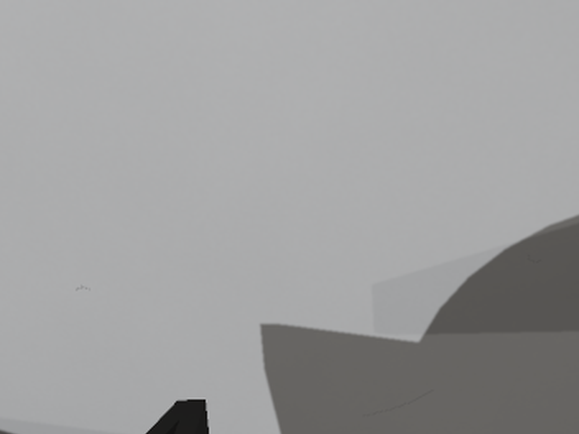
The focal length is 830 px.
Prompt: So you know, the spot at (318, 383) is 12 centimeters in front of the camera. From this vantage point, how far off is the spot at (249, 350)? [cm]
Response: 11.9 centimetres.

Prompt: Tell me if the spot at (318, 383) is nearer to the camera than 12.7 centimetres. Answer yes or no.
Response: Yes.

